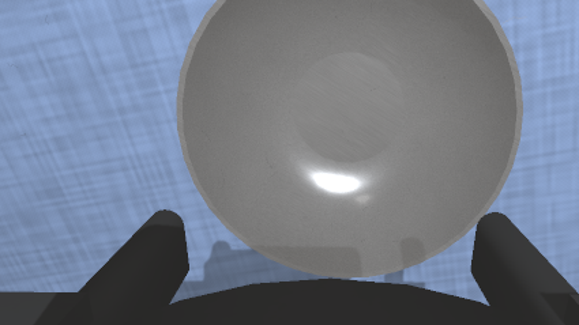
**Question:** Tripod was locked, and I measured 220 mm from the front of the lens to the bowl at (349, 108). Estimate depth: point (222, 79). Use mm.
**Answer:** 201 mm

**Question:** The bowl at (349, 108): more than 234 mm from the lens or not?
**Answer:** no

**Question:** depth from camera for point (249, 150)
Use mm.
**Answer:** 221 mm

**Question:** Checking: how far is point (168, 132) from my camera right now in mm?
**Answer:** 243 mm

